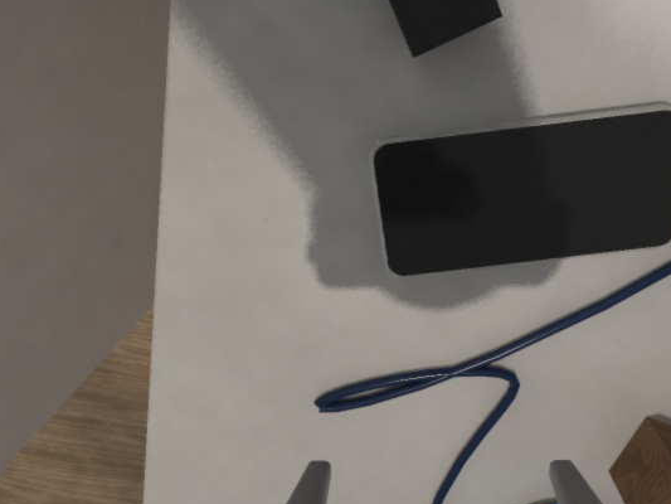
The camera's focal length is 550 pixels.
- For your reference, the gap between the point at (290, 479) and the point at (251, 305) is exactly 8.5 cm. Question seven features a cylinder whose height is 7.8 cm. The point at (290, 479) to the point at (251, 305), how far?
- 8.5 cm
